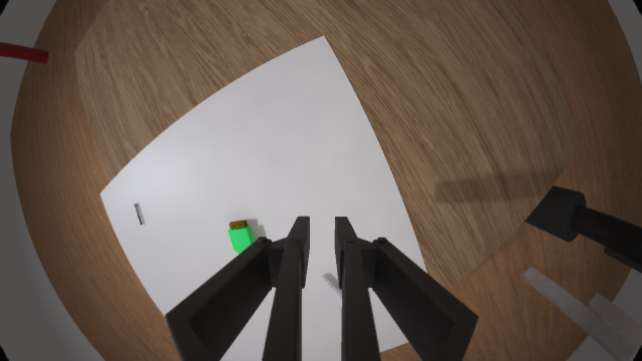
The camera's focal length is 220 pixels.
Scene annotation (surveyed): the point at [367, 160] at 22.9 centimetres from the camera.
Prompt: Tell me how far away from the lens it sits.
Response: The point at [367, 160] sits 22.9 centimetres from the camera.

